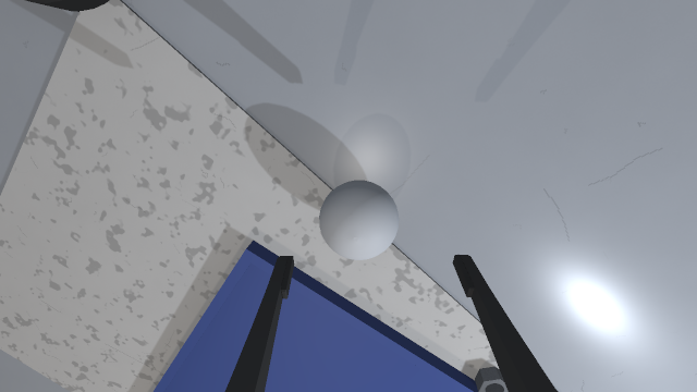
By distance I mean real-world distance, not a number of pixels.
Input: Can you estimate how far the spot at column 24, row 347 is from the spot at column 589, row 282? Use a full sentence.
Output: Going straight from the spot at column 589, row 282 to the spot at column 24, row 347 covers 0.455 m.
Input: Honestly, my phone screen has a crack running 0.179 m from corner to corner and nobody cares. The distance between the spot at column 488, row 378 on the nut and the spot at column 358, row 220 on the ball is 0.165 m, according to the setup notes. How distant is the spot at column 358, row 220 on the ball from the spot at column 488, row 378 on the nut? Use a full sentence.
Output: Going straight from the spot at column 488, row 378 on the nut to the spot at column 358, row 220 on the ball covers 0.165 m.
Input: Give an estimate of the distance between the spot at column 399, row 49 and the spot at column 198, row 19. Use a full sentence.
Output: Going straight from the spot at column 399, row 49 to the spot at column 198, row 19 covers 0.106 m.
